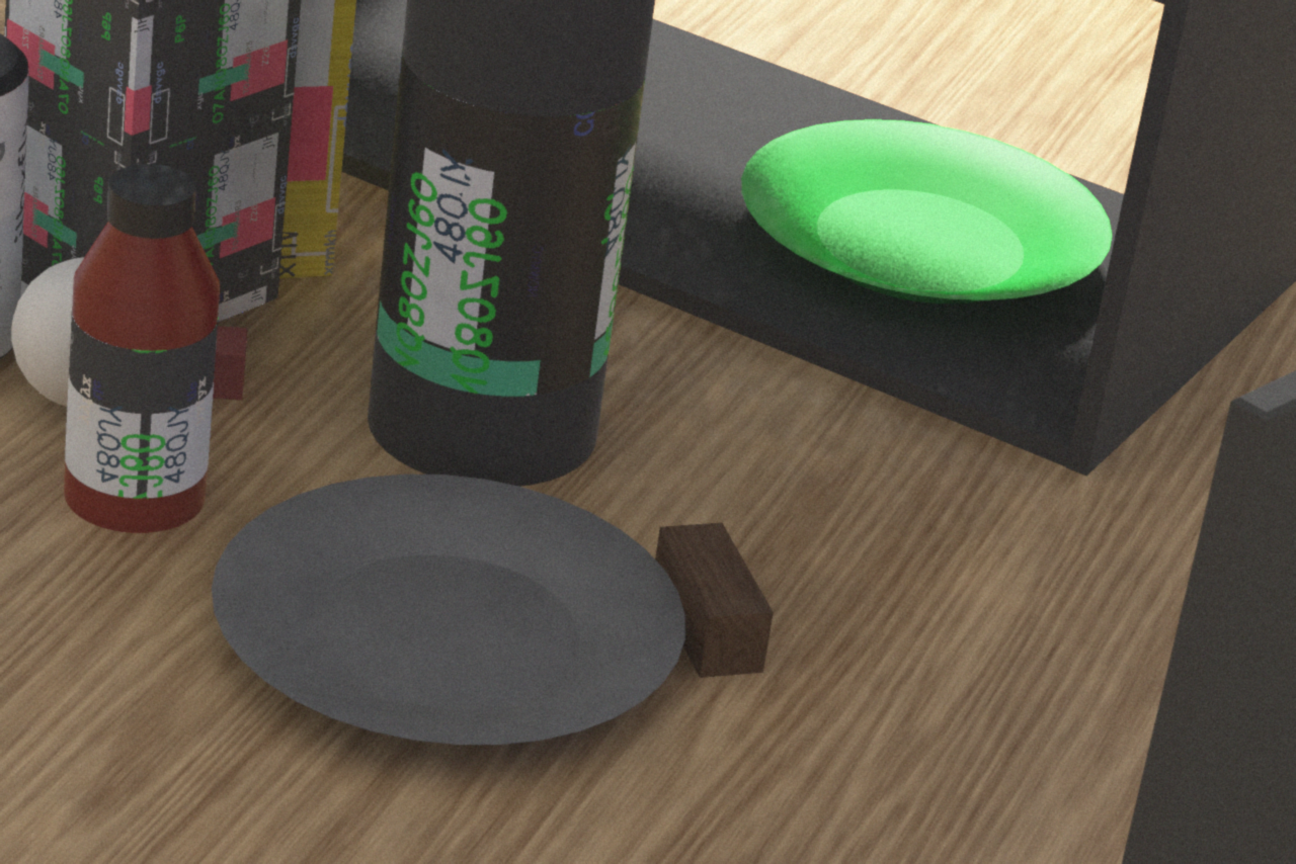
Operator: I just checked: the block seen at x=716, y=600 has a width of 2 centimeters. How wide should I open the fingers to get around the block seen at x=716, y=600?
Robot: 2 centimeters
